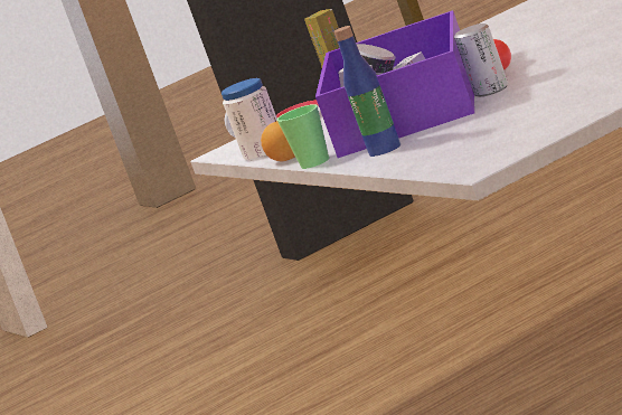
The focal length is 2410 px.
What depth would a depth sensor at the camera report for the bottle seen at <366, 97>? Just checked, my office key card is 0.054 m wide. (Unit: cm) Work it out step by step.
Physical size ≈ 5.5 cm
Opposite edges: (348, 95), (378, 85)
Apparent size = √((378 − 348)² + (95 − 85)²) = 32 px
Depth = focal length × physical size ÷ apparent size = 2410 × 5.5 ÷ 32 = 414.2 cm
